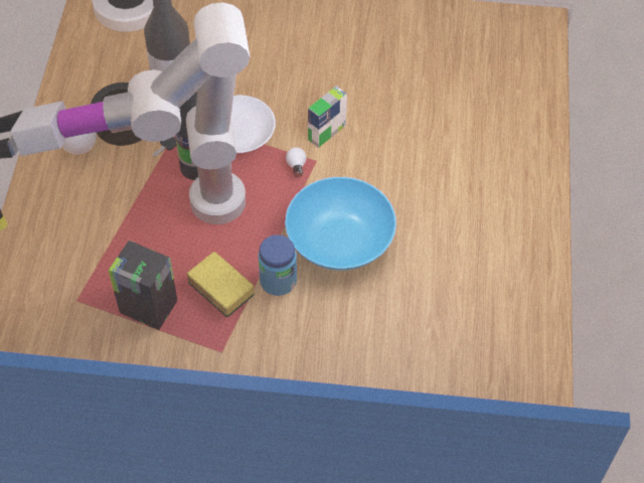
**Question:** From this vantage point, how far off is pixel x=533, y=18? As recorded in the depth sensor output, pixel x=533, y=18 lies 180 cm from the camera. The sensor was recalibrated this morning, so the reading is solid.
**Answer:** It's 180 cm.

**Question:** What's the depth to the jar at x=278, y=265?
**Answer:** 146 cm.

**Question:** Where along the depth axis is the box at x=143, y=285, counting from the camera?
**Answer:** That's 141 cm.

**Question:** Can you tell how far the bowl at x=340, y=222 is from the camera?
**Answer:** 159 cm from the camera.

